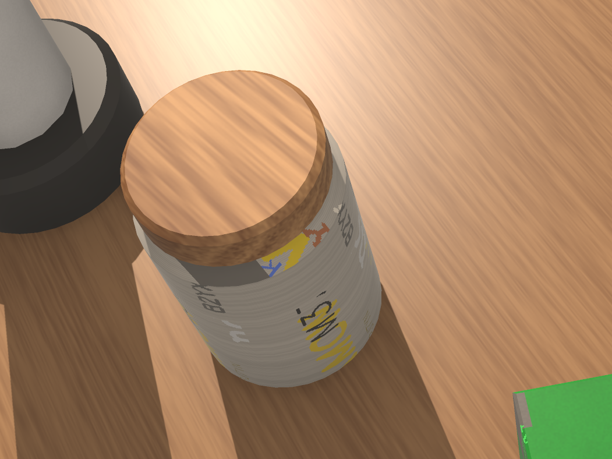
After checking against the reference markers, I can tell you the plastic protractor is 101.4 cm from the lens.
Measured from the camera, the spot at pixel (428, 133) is 41.8 cm away.
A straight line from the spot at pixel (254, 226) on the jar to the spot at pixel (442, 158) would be 13.5 cm long.
